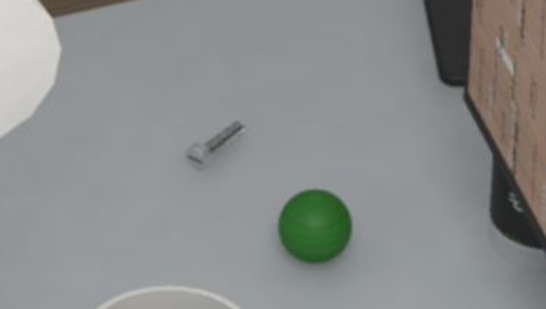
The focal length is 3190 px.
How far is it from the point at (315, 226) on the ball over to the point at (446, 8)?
0.26 m
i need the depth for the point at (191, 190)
1.77 m
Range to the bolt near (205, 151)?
1.77 m
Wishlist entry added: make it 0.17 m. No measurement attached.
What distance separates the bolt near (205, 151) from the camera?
1.77 m
